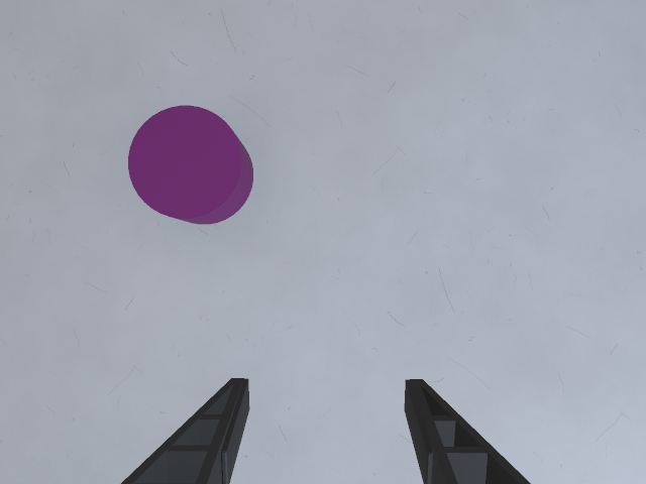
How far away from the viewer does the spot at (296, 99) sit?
The camera is separated from the spot at (296, 99) by 30.2 centimetres.
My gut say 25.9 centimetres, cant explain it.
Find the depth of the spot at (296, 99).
Measured from the camera, the spot at (296, 99) is 30.2 centimetres away.
